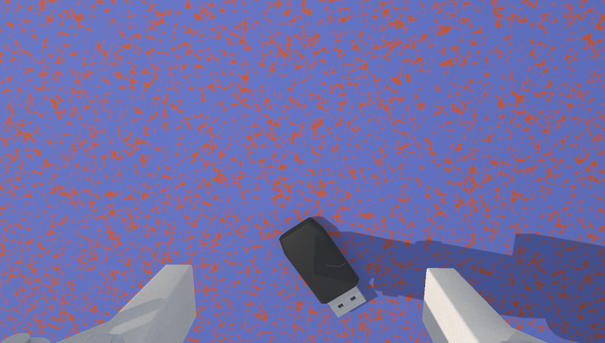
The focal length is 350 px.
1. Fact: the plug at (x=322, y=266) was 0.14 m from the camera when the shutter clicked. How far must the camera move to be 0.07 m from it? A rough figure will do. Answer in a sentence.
That would be 0.07 m.
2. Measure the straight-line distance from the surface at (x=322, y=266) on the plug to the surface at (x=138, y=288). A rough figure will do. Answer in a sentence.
I get 0.08 m.
